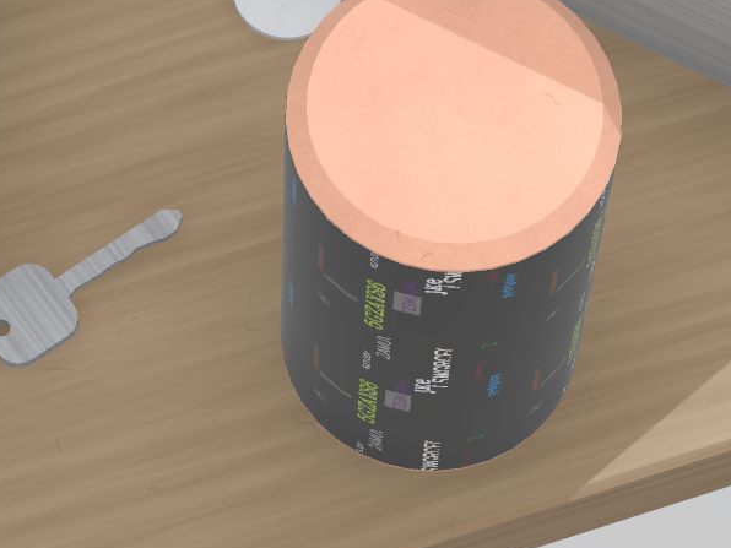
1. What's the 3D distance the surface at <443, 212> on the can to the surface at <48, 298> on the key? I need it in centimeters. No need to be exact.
approx. 15 centimetres
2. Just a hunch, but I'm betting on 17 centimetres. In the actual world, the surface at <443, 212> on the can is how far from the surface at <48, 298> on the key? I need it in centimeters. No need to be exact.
approx. 15 centimetres
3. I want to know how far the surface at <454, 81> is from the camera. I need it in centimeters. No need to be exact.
approx. 81 centimetres
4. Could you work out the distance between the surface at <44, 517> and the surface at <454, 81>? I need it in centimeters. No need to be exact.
approx. 16 centimetres
